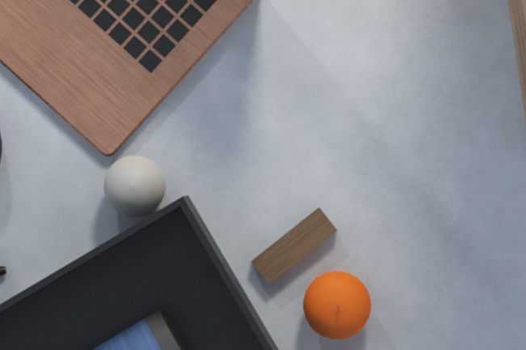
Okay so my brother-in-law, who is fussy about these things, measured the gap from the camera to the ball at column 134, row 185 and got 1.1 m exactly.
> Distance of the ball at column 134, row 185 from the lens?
1.1 m
